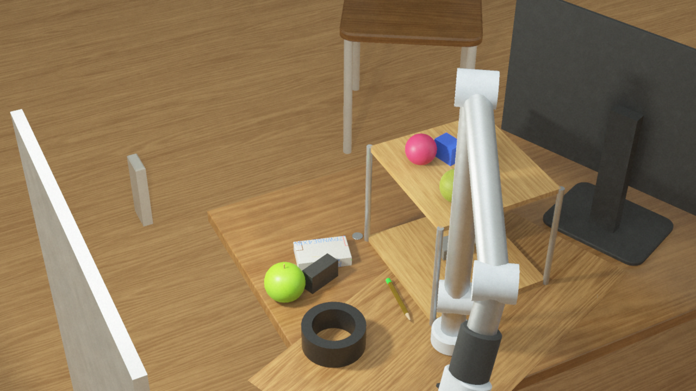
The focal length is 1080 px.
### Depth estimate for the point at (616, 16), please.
4.31 metres

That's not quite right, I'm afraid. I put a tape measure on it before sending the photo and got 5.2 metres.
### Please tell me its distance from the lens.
5.2 metres

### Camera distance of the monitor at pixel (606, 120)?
2.45 metres

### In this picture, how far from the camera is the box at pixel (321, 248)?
2.49 metres

